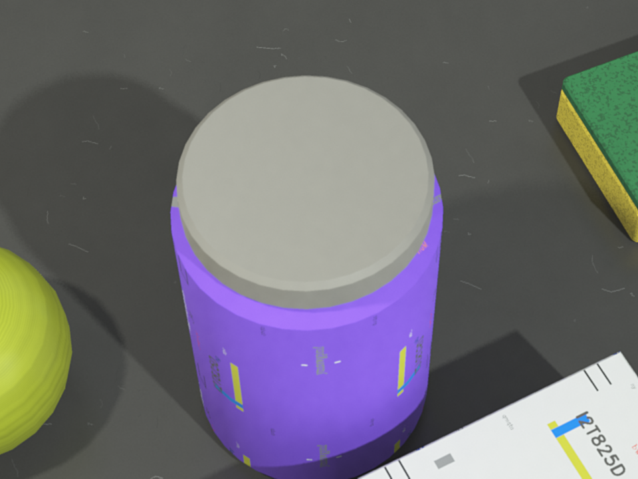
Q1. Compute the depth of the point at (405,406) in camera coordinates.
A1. 56.7 cm.

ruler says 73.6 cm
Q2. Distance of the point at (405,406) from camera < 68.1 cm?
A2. No.

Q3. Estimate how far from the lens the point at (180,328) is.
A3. 81.7 cm.

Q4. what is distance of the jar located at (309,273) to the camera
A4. 61.4 cm.

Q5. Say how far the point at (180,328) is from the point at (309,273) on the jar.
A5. 21.6 cm.

